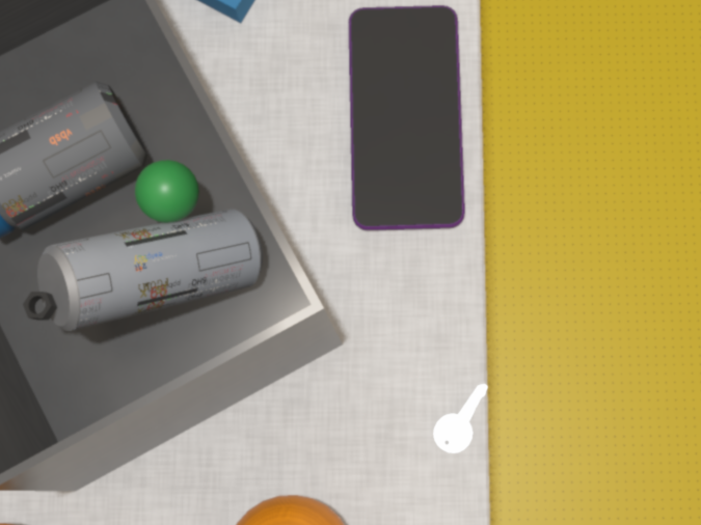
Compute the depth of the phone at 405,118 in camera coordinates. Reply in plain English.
The camera is 0.874 m from the phone at 405,118.
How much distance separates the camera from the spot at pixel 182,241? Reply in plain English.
0.798 m or so.
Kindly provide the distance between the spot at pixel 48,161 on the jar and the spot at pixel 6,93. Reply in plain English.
Around 0.103 m.
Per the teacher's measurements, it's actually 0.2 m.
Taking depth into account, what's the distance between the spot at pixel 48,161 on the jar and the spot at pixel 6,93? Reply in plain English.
Straight line: 0.2 m.
